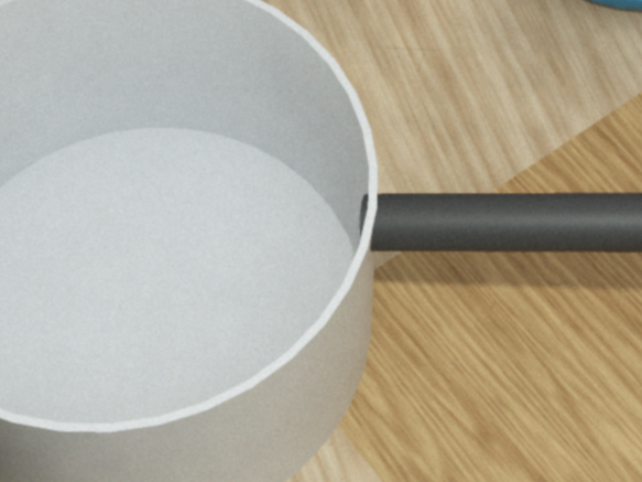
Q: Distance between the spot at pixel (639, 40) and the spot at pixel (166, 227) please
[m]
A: Approximately 0.24 metres.
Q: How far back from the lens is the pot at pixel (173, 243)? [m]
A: Approximately 0.781 metres.
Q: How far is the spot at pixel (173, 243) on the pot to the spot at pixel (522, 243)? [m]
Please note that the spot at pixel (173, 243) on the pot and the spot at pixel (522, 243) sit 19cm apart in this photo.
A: 0.19 metres.
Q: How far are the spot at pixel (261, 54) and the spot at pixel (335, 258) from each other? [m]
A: Approximately 0.098 metres.
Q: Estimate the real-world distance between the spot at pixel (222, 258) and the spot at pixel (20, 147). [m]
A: Approximately 0.102 metres.
